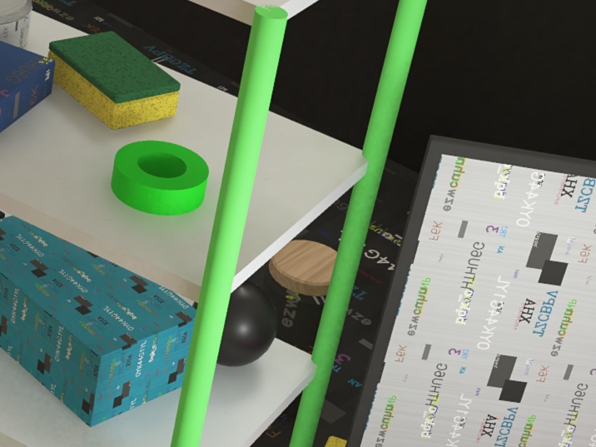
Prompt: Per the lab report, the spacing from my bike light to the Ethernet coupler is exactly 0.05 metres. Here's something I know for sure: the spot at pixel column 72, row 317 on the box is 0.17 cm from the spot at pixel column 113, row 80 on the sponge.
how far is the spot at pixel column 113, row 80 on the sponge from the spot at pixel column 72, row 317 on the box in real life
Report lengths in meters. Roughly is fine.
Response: I think there's been a mix-up: it looks like 0.17 metres, not 0.17 cm.

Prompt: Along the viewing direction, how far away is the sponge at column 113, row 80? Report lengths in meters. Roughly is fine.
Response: 1.06 metres.

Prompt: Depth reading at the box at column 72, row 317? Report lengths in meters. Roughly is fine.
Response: 1.08 metres.

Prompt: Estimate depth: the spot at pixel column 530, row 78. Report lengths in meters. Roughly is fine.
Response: 1.52 metres.

